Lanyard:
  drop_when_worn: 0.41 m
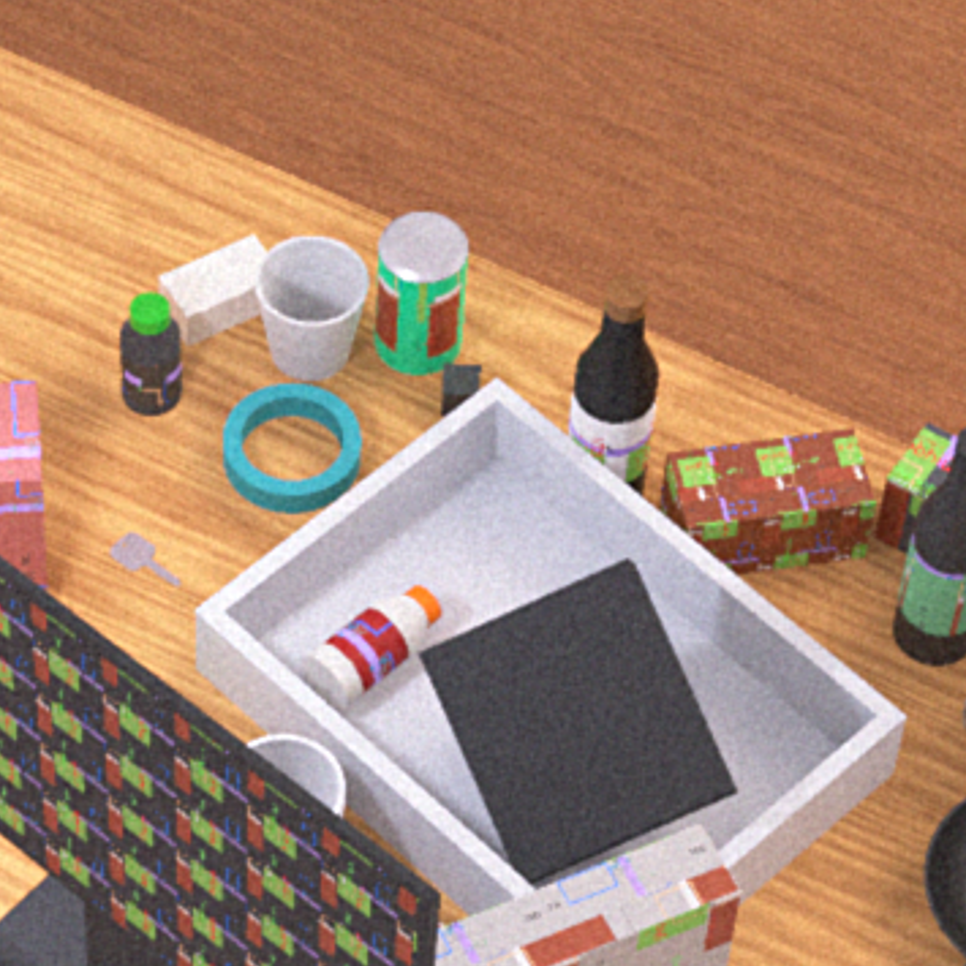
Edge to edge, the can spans 0.06 m.
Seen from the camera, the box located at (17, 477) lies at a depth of 3.09 m.
